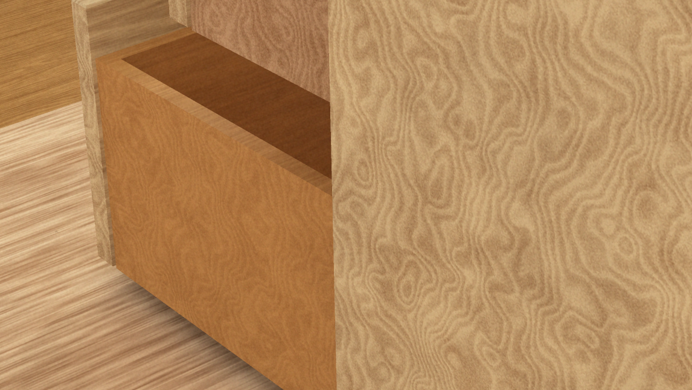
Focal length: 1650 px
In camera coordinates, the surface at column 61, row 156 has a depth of 35 inches.
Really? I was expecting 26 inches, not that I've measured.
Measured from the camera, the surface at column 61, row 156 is 35 inches away.
